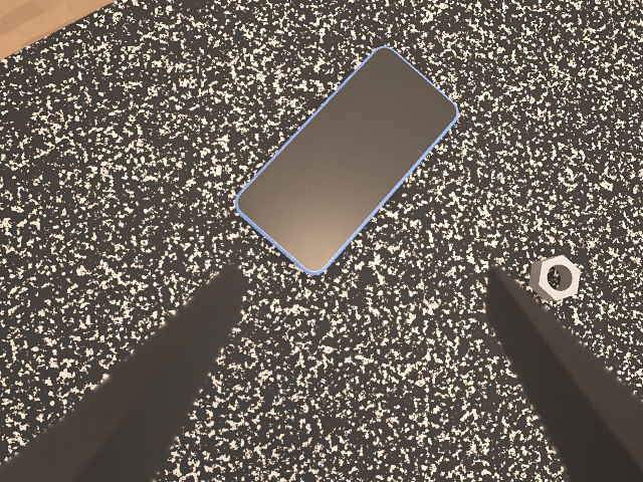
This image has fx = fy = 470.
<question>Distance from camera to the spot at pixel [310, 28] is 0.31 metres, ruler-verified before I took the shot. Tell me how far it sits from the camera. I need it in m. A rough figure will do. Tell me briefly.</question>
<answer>It's 0.31 metres away.</answer>
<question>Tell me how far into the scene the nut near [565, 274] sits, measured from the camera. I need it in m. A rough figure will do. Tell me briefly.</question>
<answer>That's 0.29 metres.</answer>
